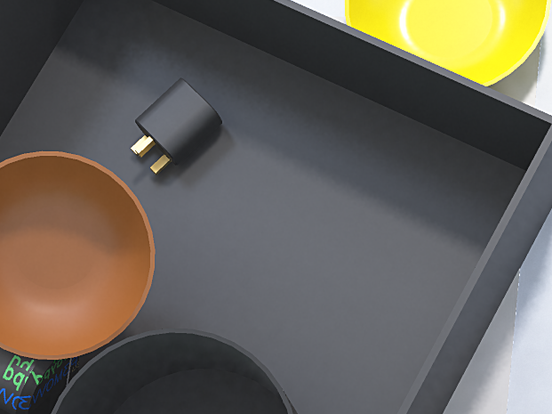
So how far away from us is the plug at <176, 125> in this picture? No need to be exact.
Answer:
124 cm
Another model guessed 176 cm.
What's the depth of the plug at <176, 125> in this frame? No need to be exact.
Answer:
124 cm
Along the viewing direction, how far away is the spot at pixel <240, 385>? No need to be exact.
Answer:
120 cm
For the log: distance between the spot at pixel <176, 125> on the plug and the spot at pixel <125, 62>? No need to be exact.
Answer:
9 cm
